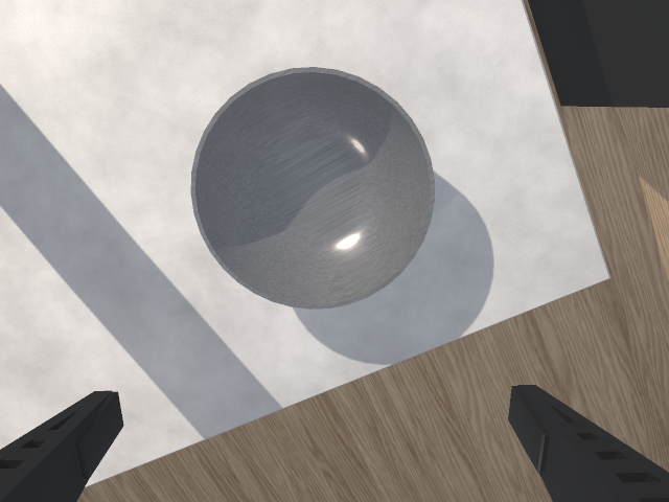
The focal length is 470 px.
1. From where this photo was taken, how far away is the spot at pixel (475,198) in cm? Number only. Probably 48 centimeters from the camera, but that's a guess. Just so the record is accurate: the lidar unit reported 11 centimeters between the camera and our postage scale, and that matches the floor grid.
36
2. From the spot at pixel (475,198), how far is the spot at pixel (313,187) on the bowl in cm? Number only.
13
